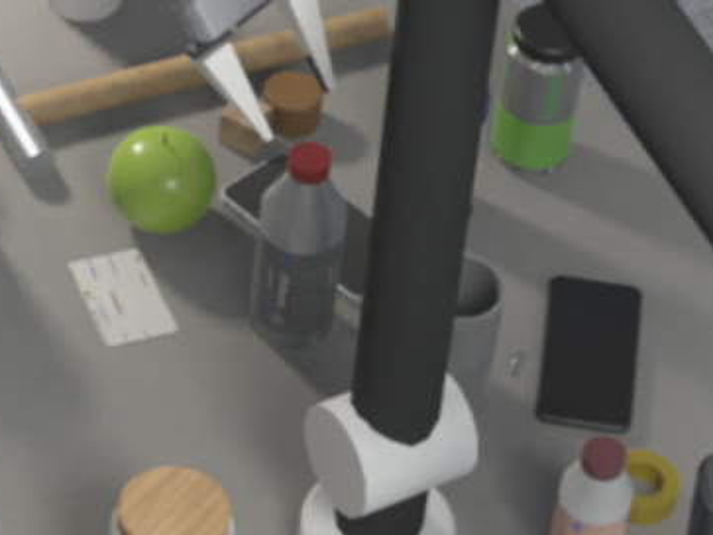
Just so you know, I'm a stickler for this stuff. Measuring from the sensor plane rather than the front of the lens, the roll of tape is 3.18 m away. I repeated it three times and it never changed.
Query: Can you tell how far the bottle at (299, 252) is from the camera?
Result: 3.14 m
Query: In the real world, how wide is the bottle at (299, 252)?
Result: 0.07 m
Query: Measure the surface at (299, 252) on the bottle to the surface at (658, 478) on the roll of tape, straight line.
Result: 0.37 m
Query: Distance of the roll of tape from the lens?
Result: 3.18 m
